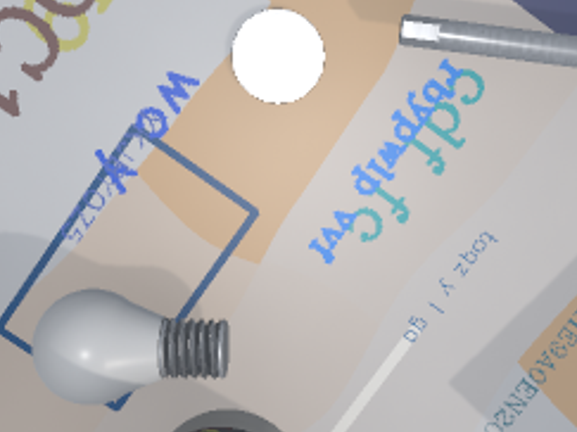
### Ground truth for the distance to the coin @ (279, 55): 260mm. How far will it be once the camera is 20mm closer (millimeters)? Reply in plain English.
That comes to 240mm.

